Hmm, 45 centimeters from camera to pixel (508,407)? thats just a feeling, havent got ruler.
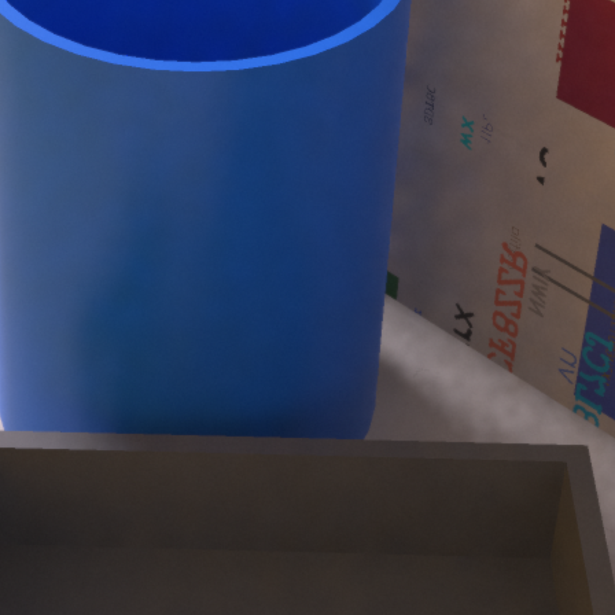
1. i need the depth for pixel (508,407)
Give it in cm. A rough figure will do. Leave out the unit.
46
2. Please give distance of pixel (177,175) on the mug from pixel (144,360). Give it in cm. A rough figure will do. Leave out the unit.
5
